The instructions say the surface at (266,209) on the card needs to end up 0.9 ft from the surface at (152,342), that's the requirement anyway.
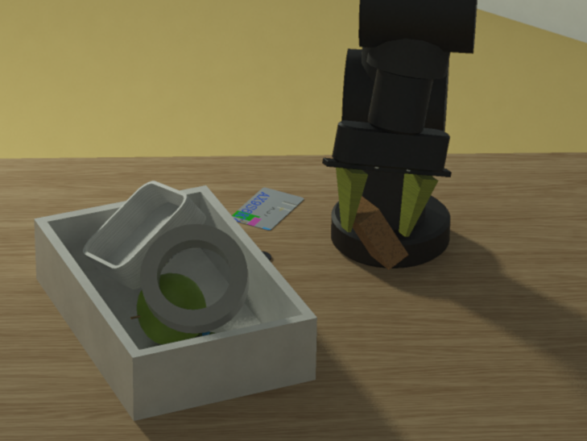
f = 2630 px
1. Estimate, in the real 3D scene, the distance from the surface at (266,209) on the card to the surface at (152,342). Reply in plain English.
Roughly 1 ft in a straight line.
